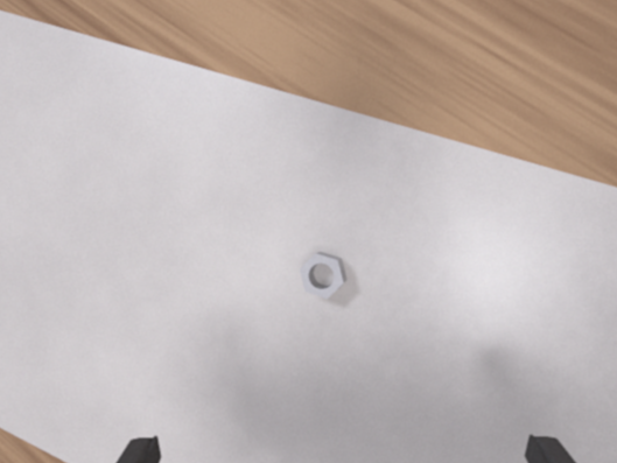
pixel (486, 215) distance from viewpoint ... 17 centimeters
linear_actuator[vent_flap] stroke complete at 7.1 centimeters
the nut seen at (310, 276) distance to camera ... 18.4 centimeters
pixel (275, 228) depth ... 19.2 centimeters
